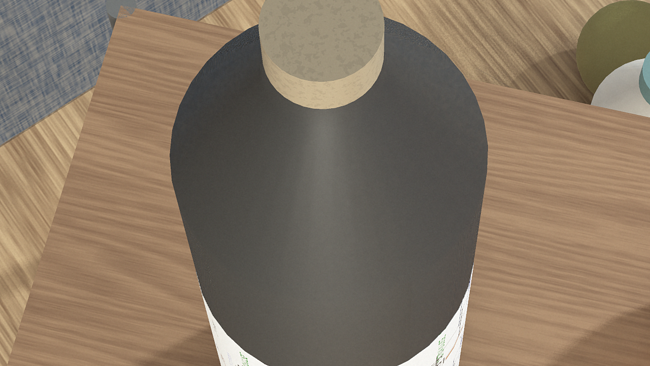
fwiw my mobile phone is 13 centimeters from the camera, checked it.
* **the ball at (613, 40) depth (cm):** 100.5
